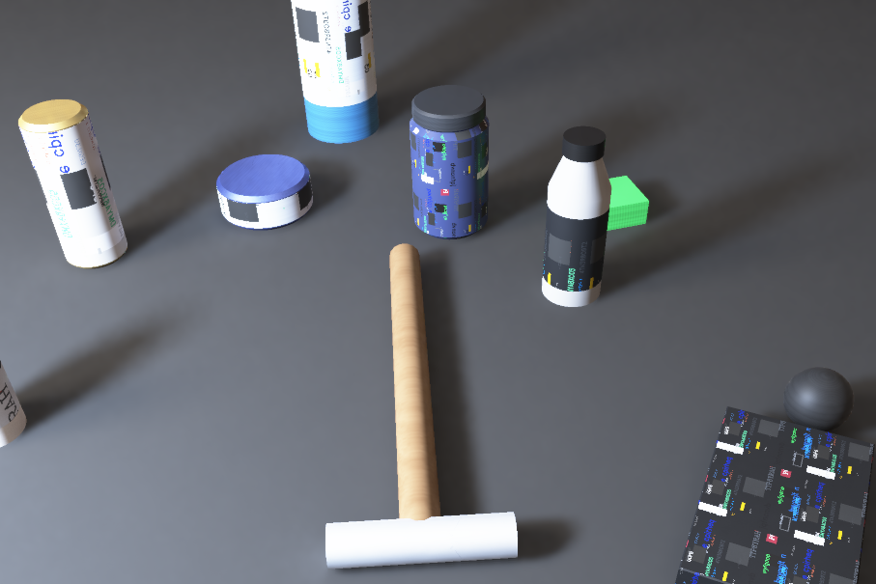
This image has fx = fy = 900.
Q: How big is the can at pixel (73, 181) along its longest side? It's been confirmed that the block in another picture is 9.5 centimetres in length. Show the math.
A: Depth: about 74.5 cm
Opposite edges: (47, 100), (103, 267)
Span in pixels = sqrt((103 - 47)^2 + (267 - 100)^2) = 176 px
Physical span = depth * span in pixels / focal length = 74.5 * 176 / 900 = 14.6 cm
